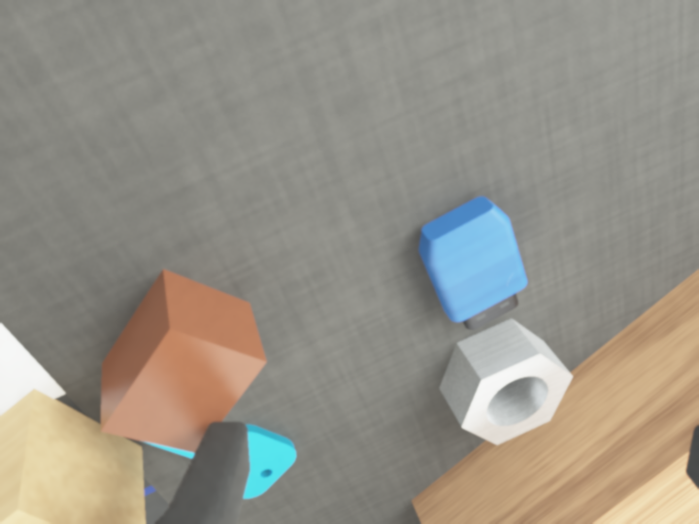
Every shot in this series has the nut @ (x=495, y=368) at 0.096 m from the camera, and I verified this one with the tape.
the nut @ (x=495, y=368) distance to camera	0.096 m
